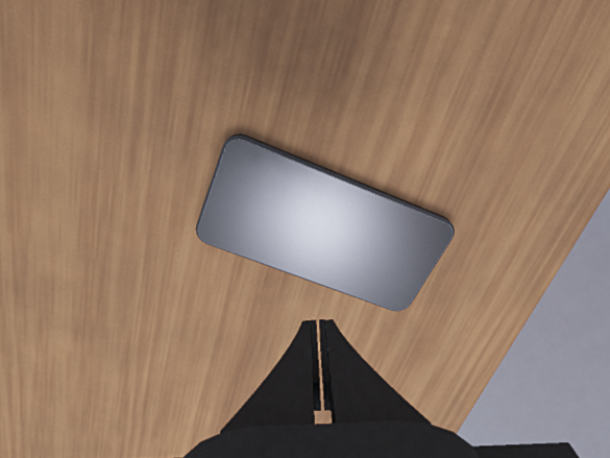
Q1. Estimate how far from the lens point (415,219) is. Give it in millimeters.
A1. 237mm

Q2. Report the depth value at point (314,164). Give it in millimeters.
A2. 227mm

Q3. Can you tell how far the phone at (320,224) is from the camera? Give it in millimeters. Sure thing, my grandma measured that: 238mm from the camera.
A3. 238mm

